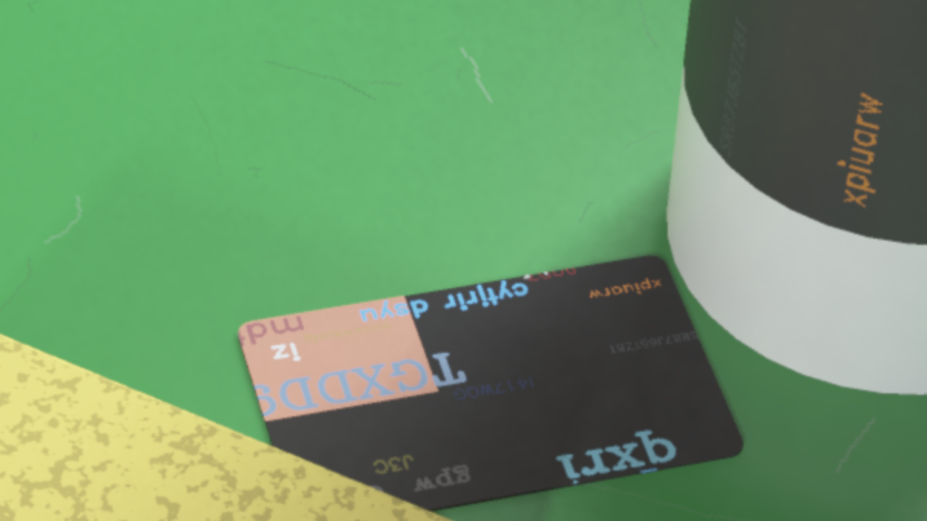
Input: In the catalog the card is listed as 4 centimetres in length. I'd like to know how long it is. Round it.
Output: 4 centimetres
